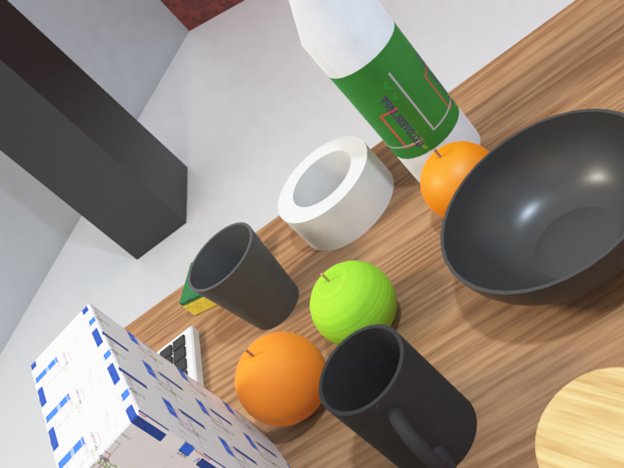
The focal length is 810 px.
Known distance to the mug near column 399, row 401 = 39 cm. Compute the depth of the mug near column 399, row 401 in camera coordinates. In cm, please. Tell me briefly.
It's 39 cm away.
